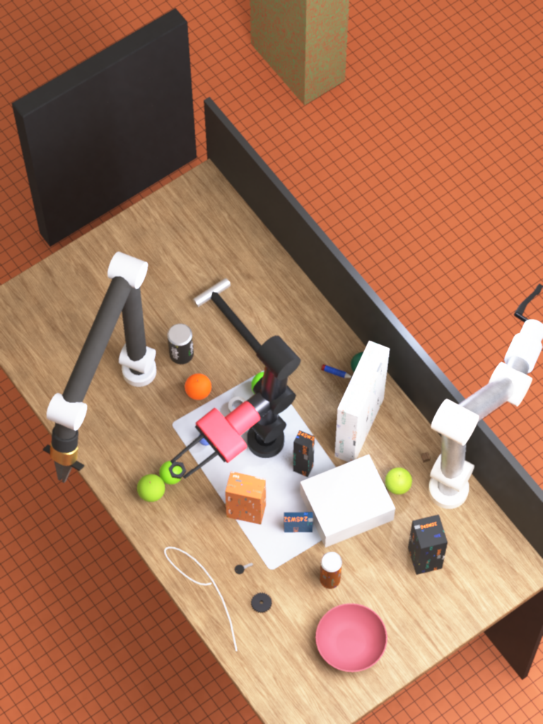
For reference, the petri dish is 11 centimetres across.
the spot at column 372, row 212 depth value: 654 centimetres
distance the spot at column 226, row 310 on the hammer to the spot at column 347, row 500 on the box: 67 centimetres
